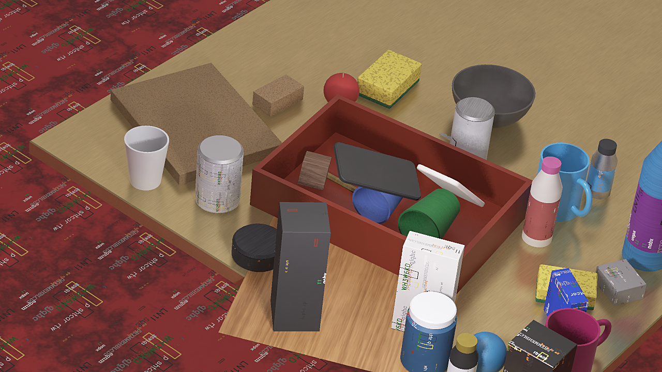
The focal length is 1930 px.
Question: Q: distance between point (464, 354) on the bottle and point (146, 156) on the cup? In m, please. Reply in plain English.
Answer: Looks like 0.65 m.

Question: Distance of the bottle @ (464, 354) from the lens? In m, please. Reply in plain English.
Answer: 2.81 m or so.

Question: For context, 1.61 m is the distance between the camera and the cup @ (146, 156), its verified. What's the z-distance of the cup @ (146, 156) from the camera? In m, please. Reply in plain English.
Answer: Depth: 1.61 m.

